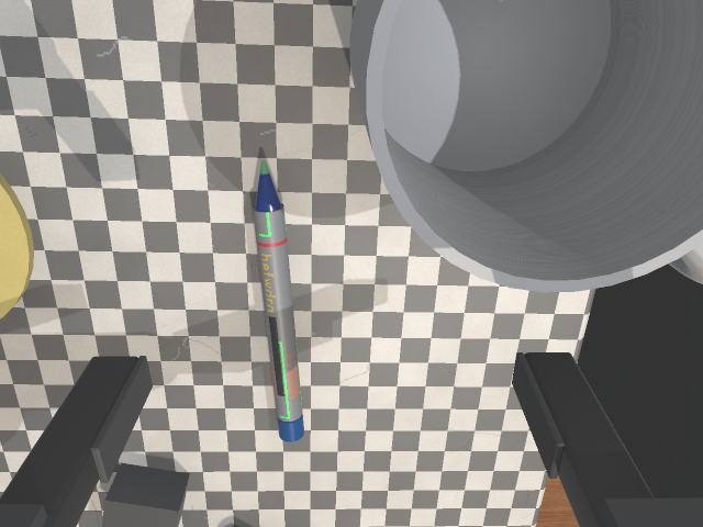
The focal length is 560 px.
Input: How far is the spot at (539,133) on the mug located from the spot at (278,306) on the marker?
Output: 0.114m
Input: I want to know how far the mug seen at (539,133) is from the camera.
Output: 0.198m
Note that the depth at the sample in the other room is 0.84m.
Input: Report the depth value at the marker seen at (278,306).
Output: 0.216m
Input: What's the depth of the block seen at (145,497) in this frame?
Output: 0.249m
